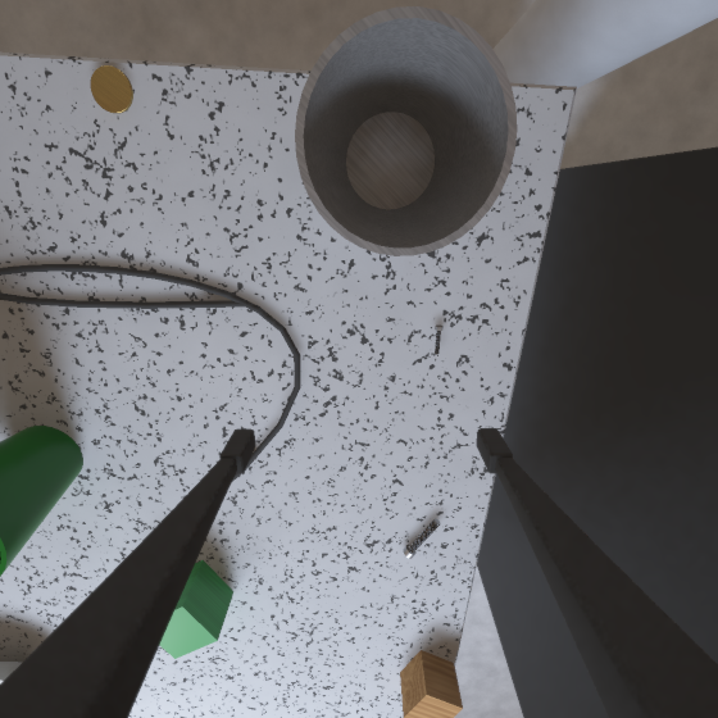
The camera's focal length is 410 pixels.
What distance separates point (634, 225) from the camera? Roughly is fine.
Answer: 57 centimeters
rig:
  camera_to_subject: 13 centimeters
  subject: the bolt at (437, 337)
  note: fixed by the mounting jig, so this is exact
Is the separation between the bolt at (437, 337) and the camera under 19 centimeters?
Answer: Yes
